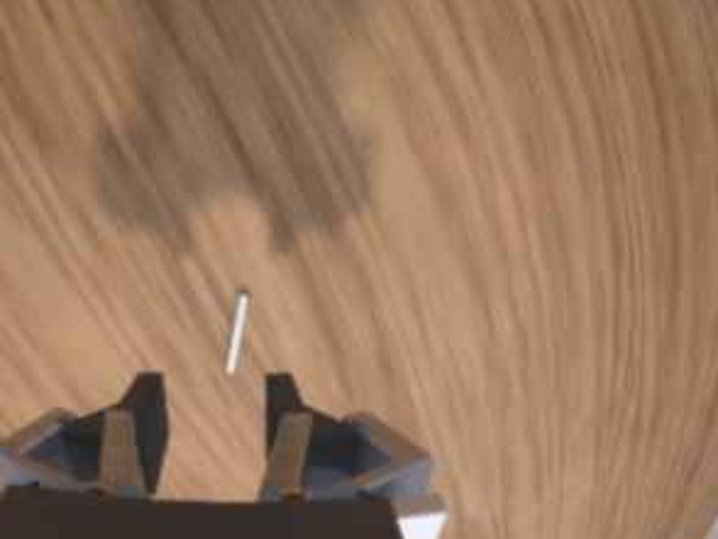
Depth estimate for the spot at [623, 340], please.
Looks like 9.6 inches.
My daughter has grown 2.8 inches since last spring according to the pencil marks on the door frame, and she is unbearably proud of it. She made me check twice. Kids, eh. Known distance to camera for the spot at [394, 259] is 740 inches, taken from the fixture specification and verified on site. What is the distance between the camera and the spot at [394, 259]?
I think there's been a mix-up: it looks like 7.5 inches, not 740 inches.
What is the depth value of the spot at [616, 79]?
Maybe 7.5 inches.
